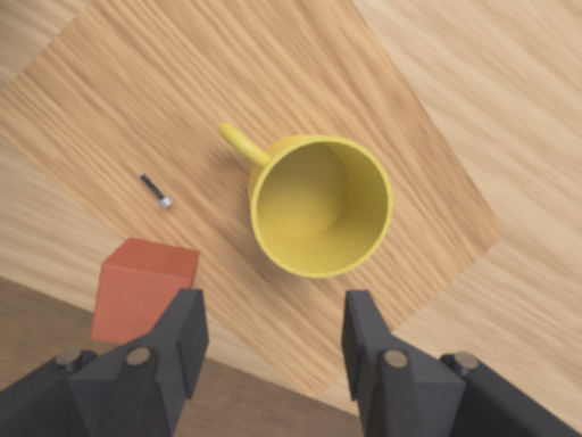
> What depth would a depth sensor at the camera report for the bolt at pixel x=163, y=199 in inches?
10.1 inches.
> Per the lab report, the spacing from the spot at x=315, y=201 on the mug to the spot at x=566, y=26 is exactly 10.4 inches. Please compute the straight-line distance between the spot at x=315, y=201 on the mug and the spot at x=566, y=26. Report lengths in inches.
10.4 inches.
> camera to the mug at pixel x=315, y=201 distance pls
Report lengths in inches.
11 inches.
